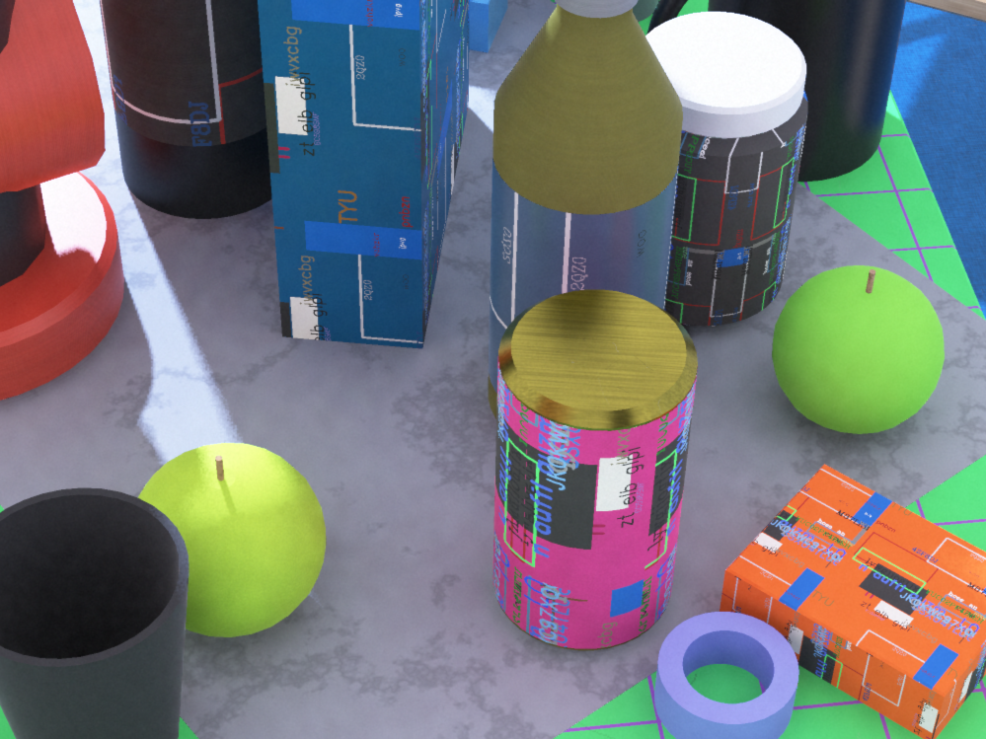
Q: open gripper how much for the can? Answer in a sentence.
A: I'd put it at 6.4 centimeters.
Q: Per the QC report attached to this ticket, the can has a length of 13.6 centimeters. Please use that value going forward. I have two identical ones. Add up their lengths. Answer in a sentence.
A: That comes to 27.2 centimeters.
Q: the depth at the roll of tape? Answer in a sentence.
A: It's 74.9 centimeters away.
